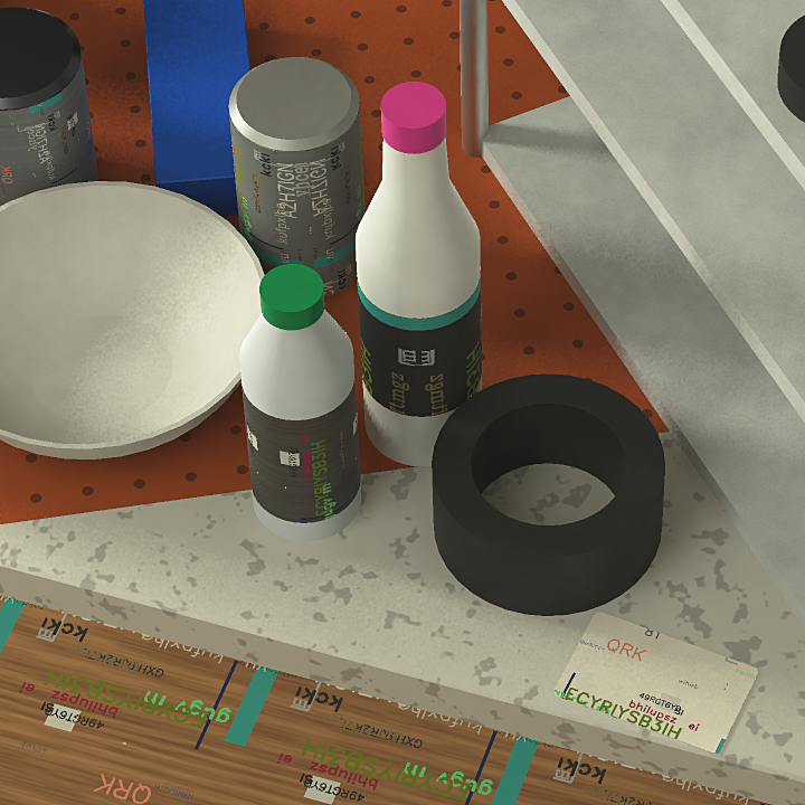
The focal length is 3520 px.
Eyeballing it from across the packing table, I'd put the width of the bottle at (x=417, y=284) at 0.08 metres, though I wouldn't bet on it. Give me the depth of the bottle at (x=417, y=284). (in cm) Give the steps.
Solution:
True size ≈ 5.9 cm
Endpoints: (357, 274), (480, 273)
Apparent size = √((480 - 357)² + (274 - 273)²) = 123 px
Distance = focal length · true size / apparent size = 3520 · 5.9 / 123 = 168.8 cm
